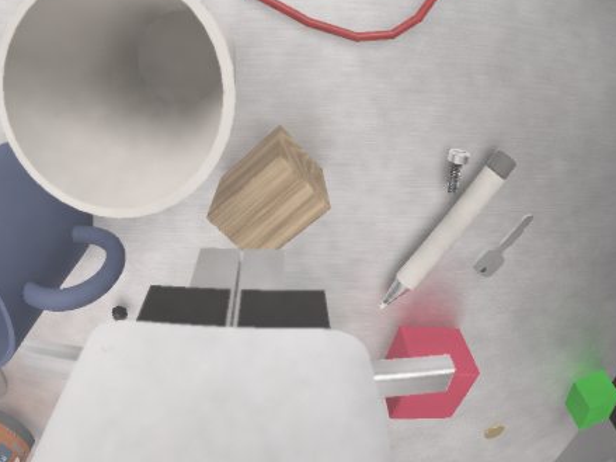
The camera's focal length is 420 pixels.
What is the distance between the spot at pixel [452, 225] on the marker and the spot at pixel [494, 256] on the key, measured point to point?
4.8cm
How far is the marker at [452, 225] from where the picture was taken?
22.3cm
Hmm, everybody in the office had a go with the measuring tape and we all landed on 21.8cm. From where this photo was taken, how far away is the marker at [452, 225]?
21.8cm
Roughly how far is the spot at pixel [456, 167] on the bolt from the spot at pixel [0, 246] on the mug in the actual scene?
21.5cm
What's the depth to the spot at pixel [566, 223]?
23.8cm
